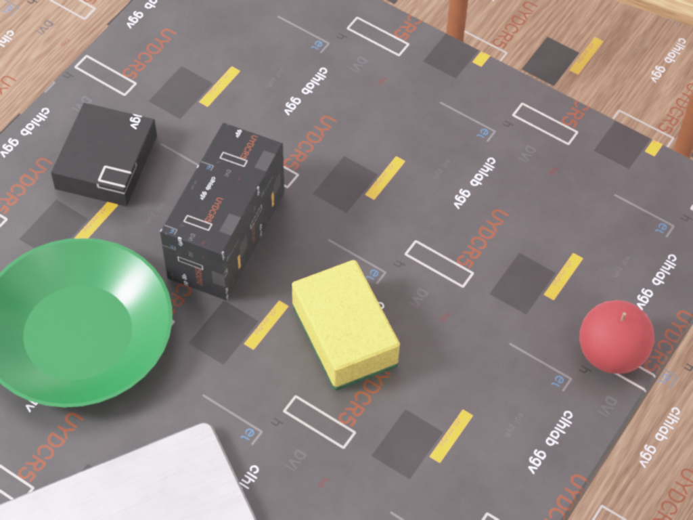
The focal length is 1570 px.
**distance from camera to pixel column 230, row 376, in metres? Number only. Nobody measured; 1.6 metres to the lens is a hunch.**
1.3

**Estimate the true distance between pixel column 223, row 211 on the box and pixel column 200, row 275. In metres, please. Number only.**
0.06

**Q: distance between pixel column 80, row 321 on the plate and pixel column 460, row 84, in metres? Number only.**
0.42

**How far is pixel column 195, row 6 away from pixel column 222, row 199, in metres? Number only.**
0.29

